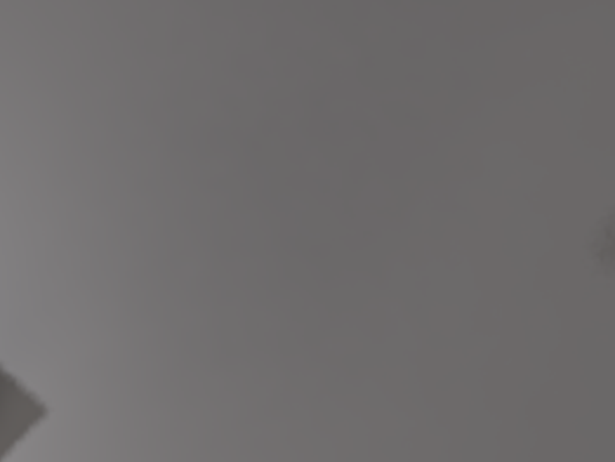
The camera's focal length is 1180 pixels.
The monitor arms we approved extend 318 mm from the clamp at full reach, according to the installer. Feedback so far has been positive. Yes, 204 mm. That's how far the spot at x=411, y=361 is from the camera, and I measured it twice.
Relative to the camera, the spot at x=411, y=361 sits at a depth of 204 mm.
